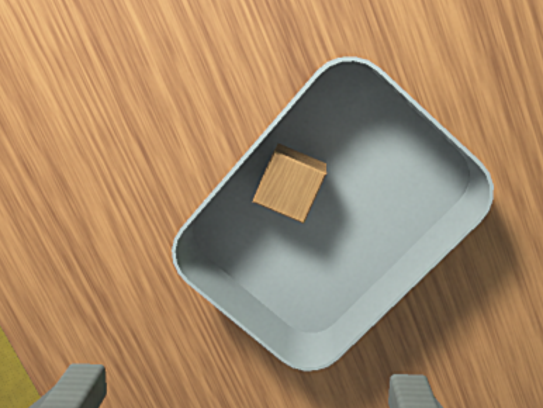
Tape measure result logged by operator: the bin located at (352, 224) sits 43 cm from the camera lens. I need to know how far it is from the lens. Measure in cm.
43 cm
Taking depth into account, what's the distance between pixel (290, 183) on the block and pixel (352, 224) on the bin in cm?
7.1 cm
